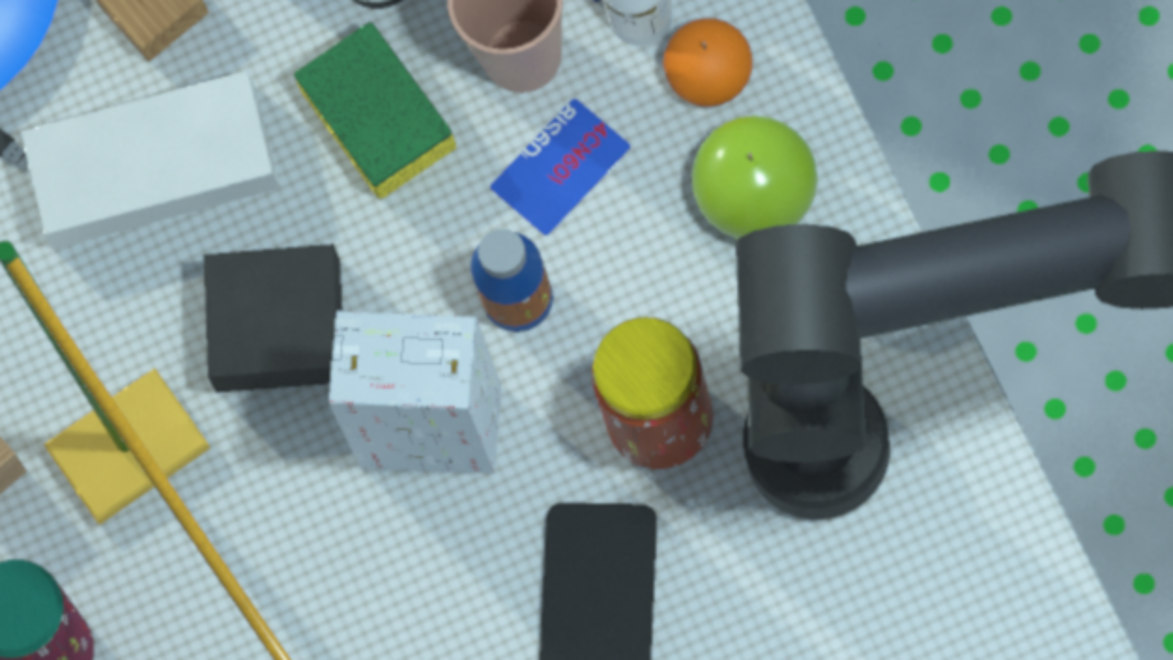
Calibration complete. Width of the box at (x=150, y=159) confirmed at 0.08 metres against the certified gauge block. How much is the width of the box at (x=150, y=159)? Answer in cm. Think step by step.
Actual span = 8.0 cm (your figure)
Answer: 8.0 cm
